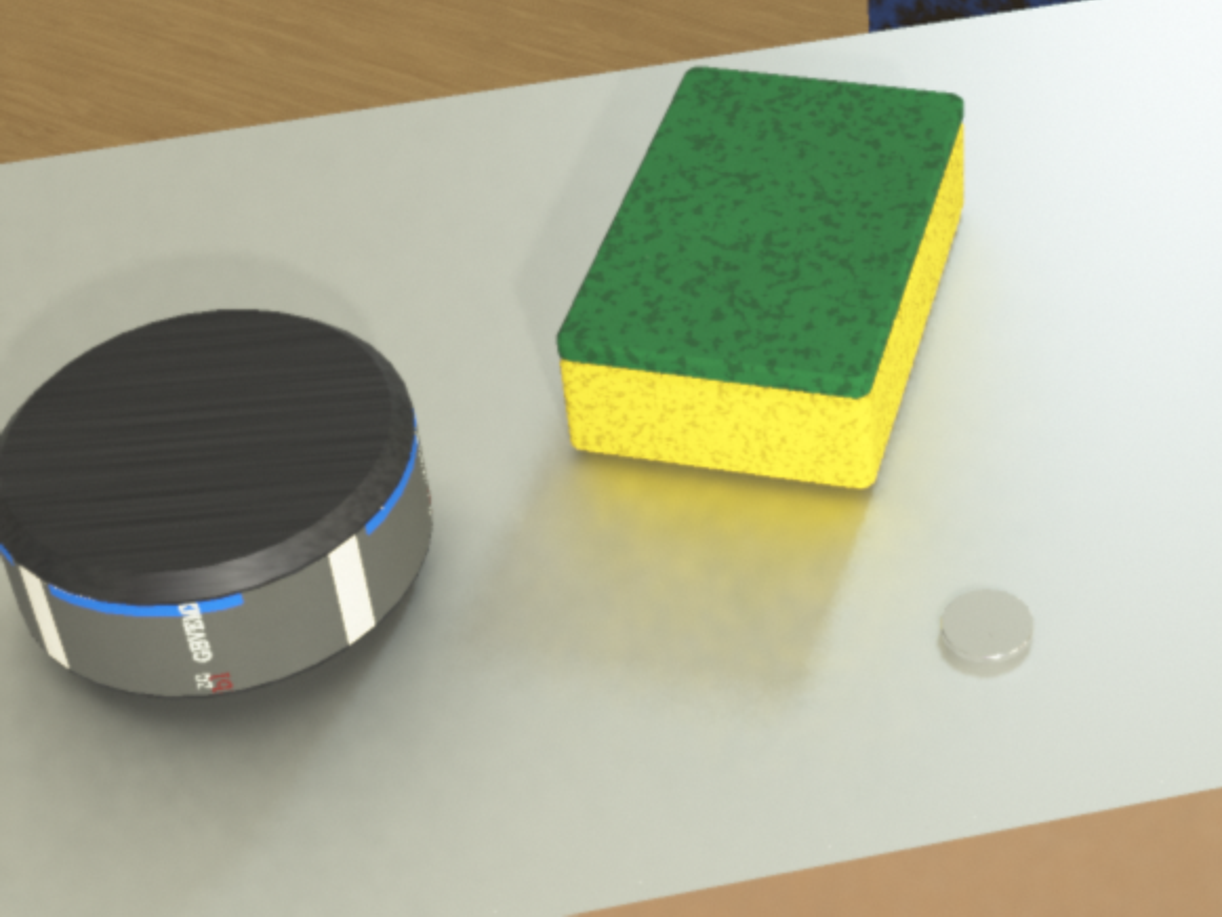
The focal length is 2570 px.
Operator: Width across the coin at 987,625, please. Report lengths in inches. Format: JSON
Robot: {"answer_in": 0.7}
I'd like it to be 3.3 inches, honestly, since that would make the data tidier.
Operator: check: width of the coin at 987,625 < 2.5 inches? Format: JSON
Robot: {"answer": true}
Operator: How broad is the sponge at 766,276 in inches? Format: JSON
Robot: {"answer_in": 2.9}
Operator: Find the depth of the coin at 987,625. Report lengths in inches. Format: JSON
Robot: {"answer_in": 20.1}
